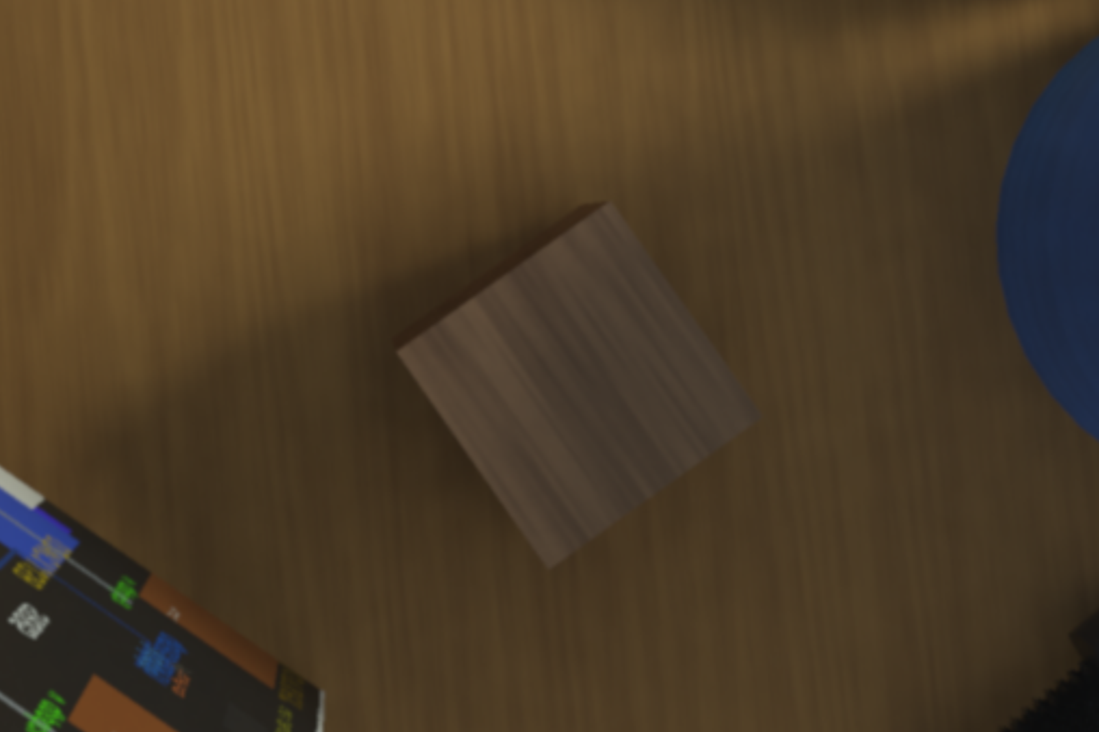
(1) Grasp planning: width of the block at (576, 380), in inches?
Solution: 1.2
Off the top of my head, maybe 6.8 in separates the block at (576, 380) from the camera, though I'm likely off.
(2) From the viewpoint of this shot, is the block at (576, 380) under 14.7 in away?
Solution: Yep.
